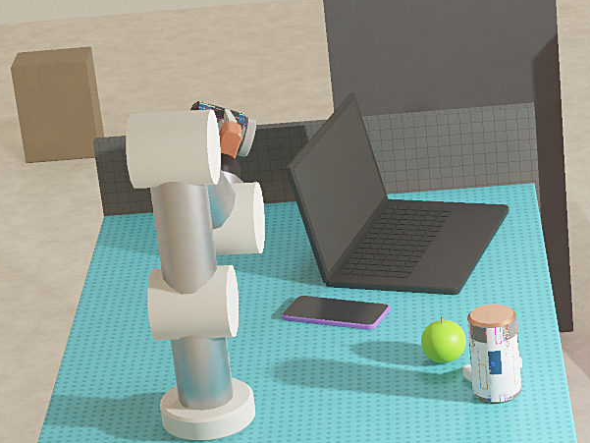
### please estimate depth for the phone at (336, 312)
Depth: 10.5 feet.

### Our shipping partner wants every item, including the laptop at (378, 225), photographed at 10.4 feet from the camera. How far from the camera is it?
The camera is 11.4 feet from the laptop at (378, 225).

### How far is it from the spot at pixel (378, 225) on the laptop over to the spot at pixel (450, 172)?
I get 0.8 feet.

